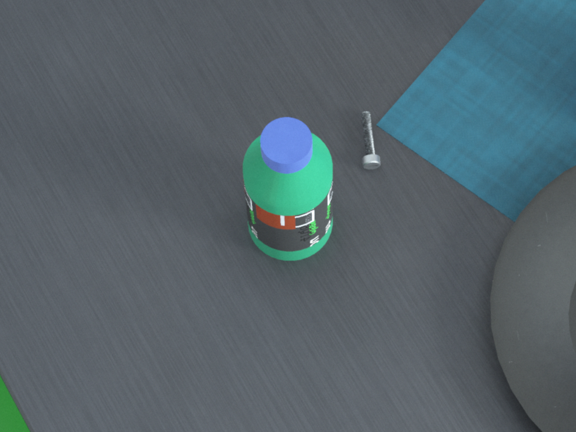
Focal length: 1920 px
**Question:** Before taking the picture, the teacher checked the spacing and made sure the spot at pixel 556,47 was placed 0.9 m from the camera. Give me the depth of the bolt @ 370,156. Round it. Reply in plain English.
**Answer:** 0.87 m.

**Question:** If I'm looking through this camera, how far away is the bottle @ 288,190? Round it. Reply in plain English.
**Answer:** The camera is 0.8 m from the bottle @ 288,190.

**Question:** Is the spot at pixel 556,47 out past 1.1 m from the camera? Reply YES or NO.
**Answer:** NO

